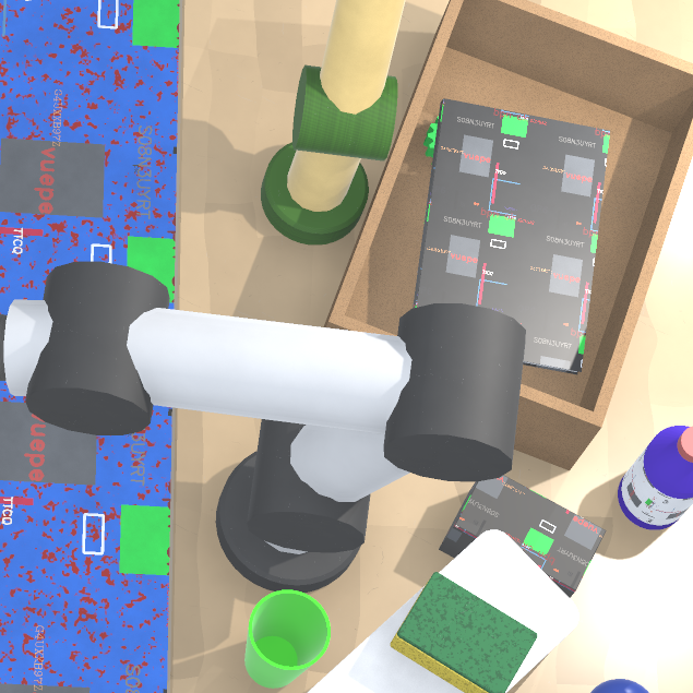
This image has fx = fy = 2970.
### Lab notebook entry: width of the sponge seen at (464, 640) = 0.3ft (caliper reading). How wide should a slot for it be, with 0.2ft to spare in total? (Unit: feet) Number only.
0.5

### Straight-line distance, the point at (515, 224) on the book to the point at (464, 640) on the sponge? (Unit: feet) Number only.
1.6

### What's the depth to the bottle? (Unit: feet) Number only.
8.2

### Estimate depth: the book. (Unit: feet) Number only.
8.6

